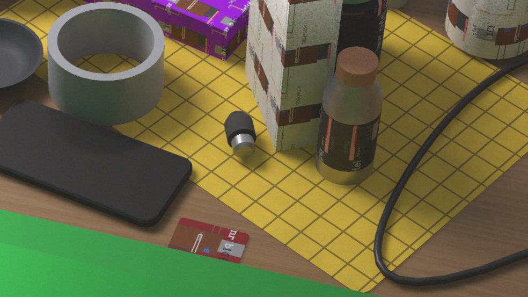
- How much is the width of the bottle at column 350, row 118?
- about 0.04 metres
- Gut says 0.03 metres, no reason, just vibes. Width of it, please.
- about 0.04 metres
